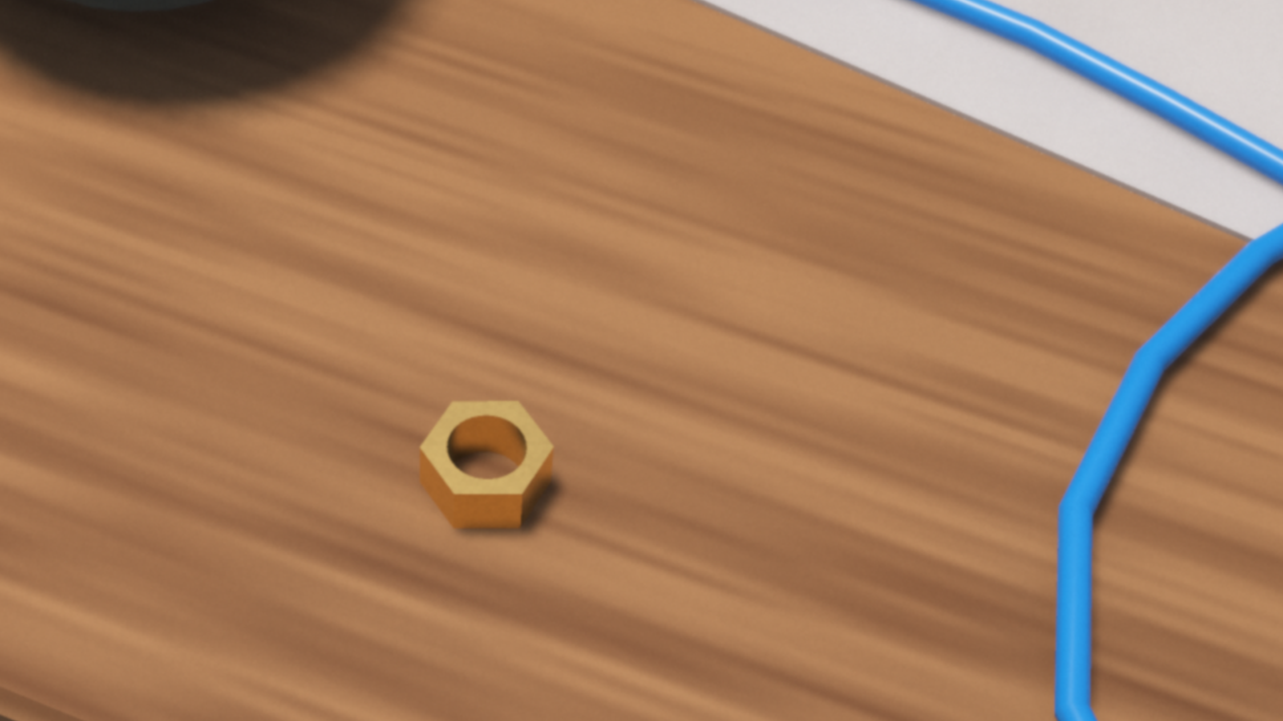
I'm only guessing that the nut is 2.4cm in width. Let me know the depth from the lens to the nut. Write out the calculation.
True span ≈ 1.4 cm
Edge pixels: (420, 464), (551, 464)
Span in the image = 551 − 420 = 131 px
Focal length ≈ 2430 px
Distance = focal length × true span ÷ span in the image = 2430 × 1.4 ÷ 131 = 26.0 cm
